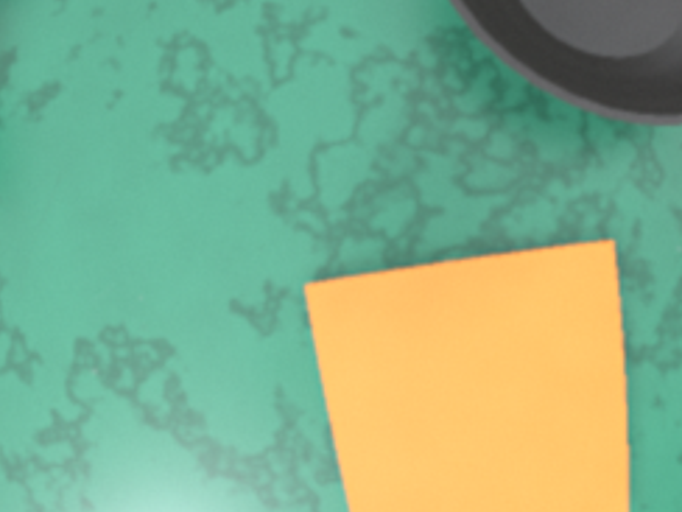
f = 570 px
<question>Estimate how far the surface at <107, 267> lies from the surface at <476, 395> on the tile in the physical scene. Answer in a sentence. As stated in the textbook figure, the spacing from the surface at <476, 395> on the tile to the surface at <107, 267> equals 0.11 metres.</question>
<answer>Going straight from the surface at <476, 395> on the tile to the surface at <107, 267> covers 0.11 metres.</answer>
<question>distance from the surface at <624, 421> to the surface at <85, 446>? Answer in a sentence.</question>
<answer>Between the surface at <624, 421> and the surface at <85, 446>, the distance is 0.163 metres.</answer>
